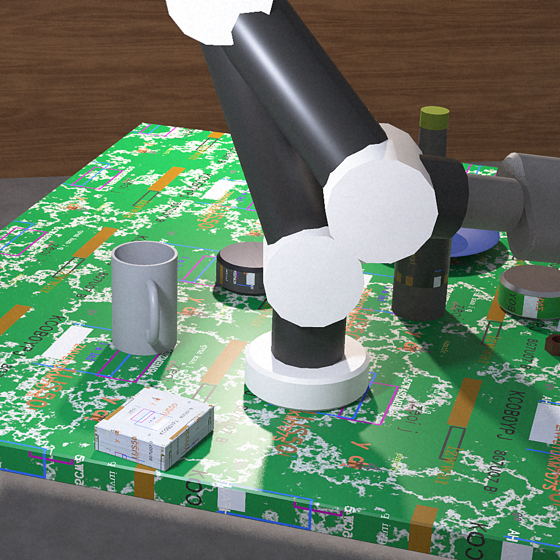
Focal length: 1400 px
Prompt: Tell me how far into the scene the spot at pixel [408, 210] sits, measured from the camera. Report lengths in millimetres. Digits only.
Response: 1164

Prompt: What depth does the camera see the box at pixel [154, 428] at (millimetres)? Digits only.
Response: 1248

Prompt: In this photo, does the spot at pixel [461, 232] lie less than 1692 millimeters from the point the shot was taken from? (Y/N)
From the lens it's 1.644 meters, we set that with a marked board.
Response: Y

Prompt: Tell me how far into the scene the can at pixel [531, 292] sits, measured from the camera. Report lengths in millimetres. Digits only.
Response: 1427

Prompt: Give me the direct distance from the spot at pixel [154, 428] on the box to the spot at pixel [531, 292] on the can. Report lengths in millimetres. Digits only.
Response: 461

